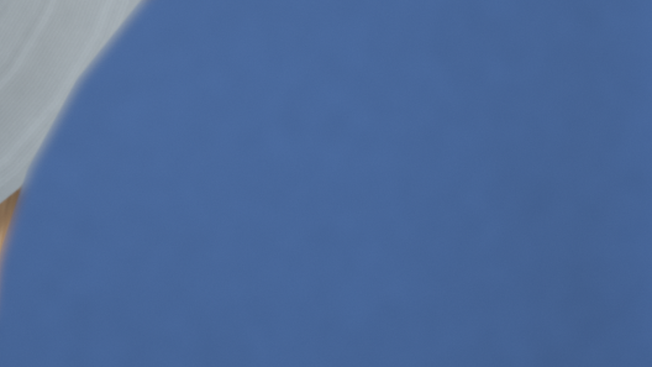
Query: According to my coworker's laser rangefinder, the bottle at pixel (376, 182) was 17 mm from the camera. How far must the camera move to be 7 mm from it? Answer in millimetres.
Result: 10 mm.
